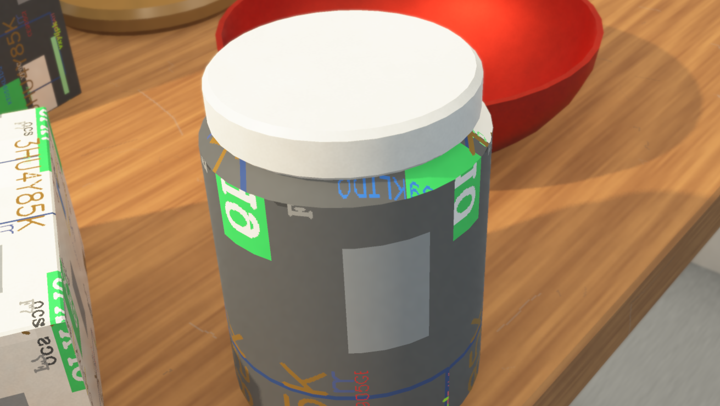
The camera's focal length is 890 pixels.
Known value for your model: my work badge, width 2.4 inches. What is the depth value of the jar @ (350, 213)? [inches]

9.2 inches, roughly.

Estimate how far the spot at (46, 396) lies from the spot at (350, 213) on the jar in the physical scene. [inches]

Roughly 4.2 inches.

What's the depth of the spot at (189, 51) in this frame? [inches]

21.7 inches, roughly.

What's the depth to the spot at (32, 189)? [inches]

Roughly 11.8 inches.

